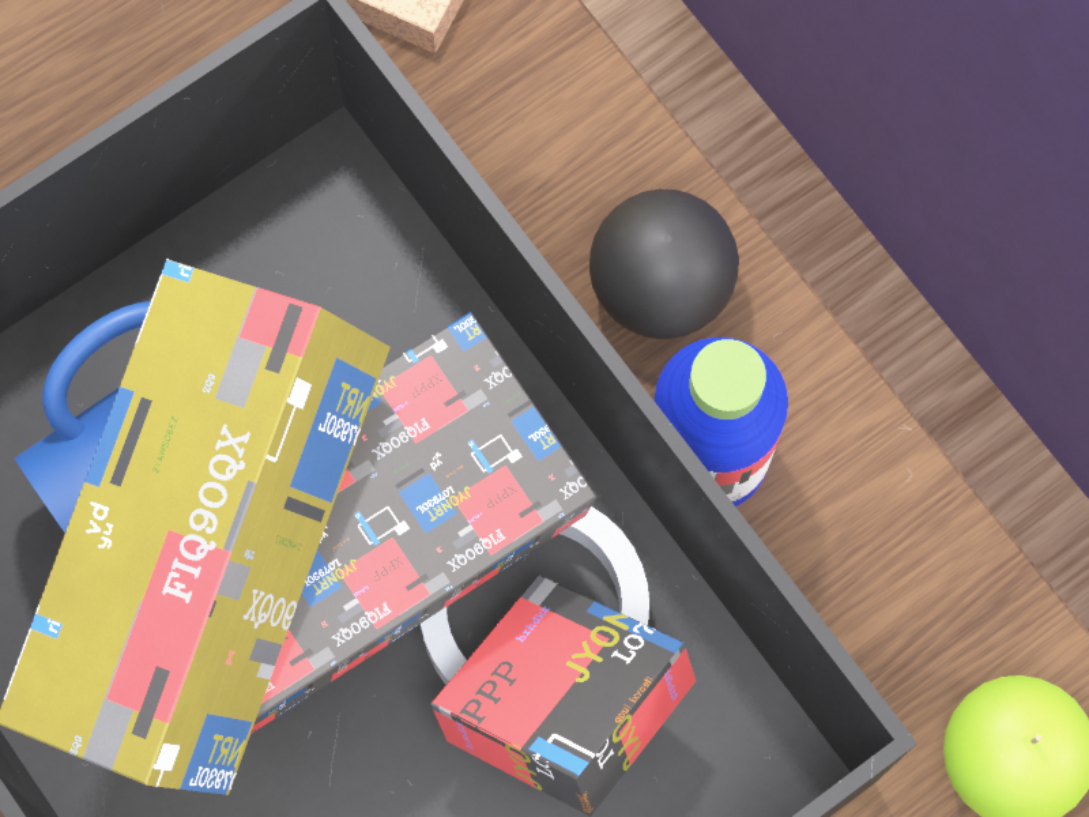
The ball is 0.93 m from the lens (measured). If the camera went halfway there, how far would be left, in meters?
0.465 m
